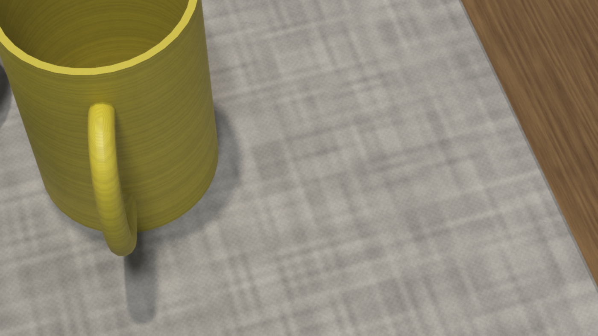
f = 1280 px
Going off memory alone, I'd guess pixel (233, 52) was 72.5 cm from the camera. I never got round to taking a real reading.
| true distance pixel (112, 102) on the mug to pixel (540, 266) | 19.5 cm |
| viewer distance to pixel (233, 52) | 60 cm |
